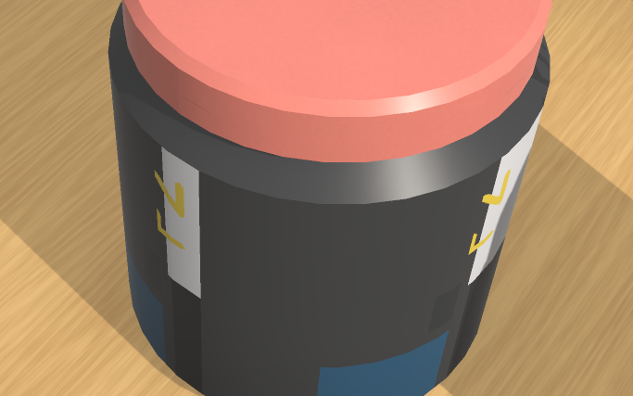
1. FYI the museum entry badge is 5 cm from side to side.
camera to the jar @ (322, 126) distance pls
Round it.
20 cm.
